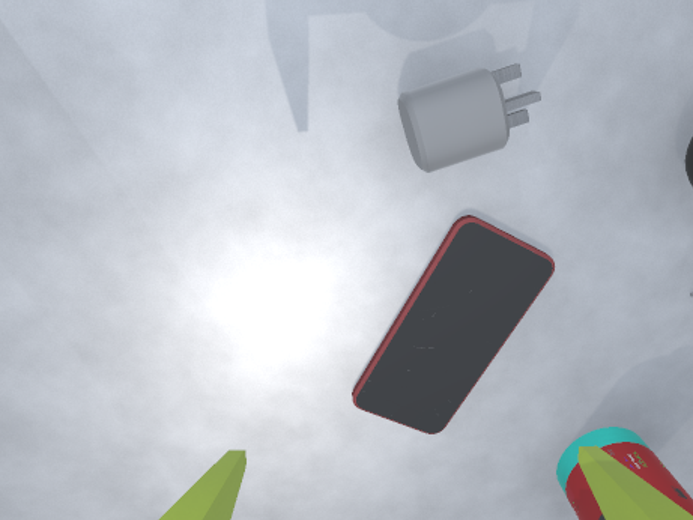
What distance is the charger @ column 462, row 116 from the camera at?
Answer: The charger @ column 462, row 116 sits about 20.9 cm away.
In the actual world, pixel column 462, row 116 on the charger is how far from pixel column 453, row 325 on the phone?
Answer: Roughly 12.9 cm in a straight line.
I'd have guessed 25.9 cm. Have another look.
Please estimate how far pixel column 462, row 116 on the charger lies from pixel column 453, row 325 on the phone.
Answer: Roughly 12.9 cm.
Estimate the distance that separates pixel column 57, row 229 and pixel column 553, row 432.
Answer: Close to 33.4 cm.
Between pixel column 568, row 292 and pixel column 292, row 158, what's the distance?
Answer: Estimated: 18.3 cm.
